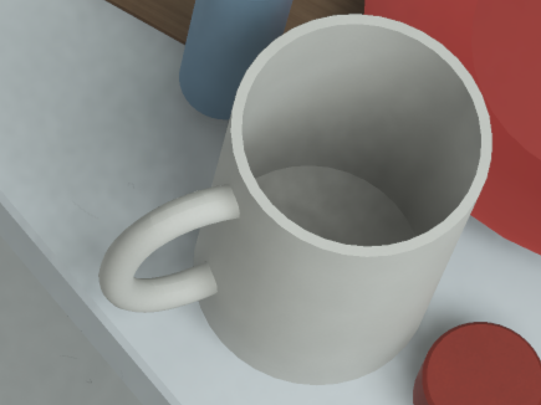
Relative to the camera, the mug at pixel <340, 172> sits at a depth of 107.4 cm.
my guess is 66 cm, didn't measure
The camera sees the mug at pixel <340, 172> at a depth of 107.4 cm.
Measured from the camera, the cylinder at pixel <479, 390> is 103.6 cm away.
